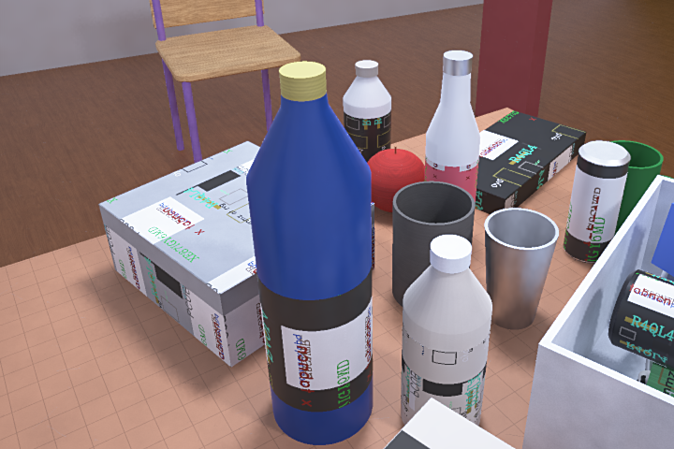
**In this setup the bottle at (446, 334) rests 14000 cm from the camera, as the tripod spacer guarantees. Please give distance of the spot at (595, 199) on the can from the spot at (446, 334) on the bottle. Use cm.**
30.5 cm.

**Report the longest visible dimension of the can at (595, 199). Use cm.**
13.8 cm.

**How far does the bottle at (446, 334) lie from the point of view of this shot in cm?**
About 47.9 cm, going by the photo. Is 14000 cm a typo?

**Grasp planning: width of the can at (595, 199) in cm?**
5 cm.

